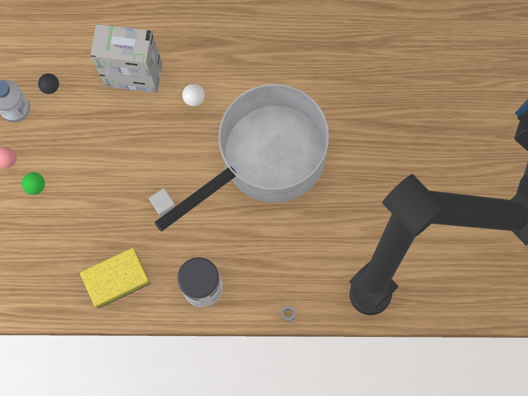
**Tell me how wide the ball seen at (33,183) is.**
about 0.04 m

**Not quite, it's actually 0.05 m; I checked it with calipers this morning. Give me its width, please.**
0.05 m

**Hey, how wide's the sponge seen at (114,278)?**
about 0.09 m

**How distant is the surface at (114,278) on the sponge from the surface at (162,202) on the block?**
about 0.2 m

